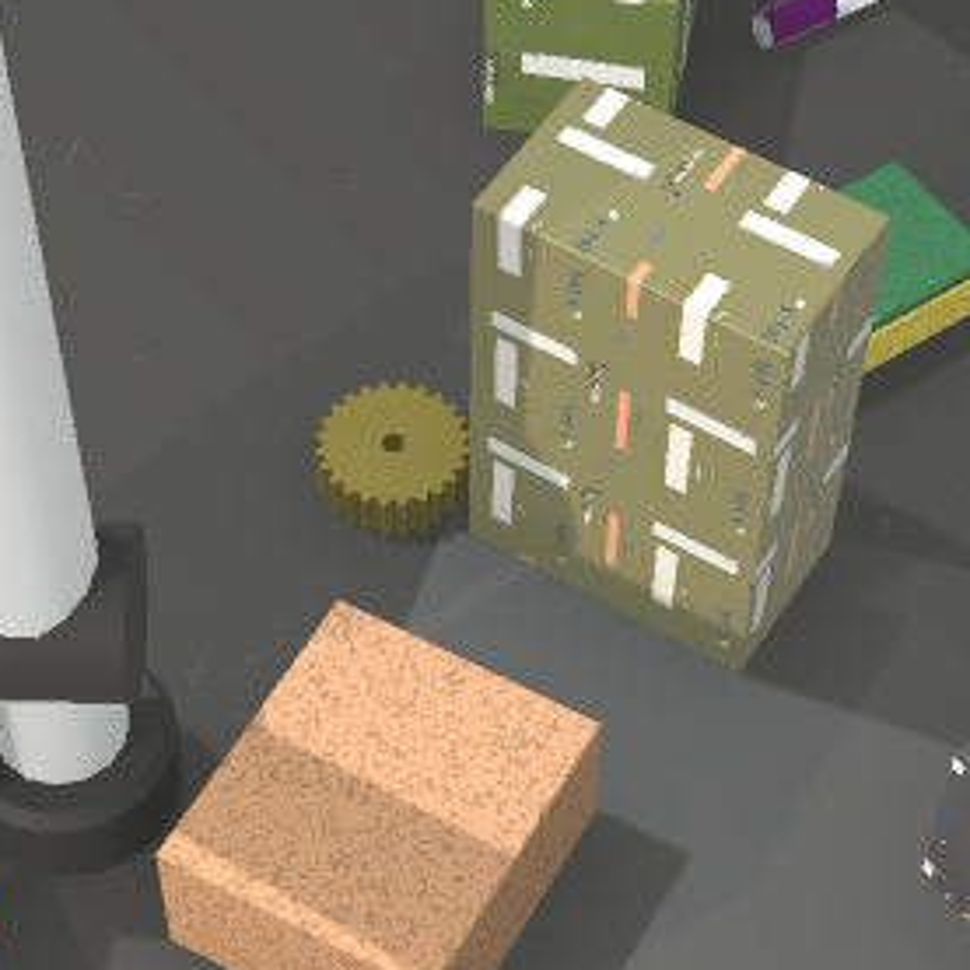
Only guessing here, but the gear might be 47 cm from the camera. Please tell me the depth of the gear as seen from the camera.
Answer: 93.7 cm
